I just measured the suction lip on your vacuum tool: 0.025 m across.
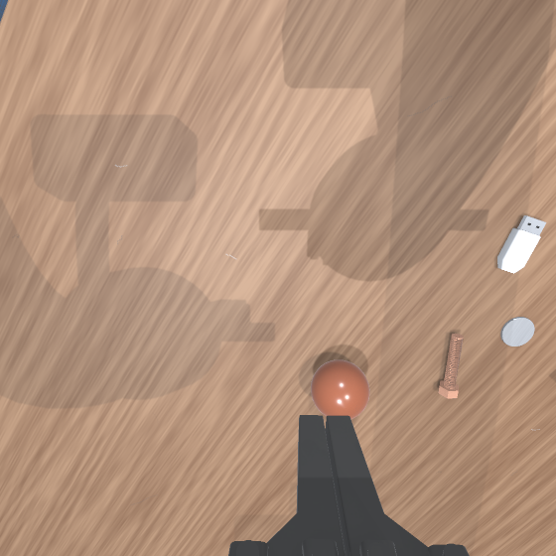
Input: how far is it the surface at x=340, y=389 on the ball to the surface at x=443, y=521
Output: approx. 0.203 m
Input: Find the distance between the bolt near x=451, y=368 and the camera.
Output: approx. 0.243 m
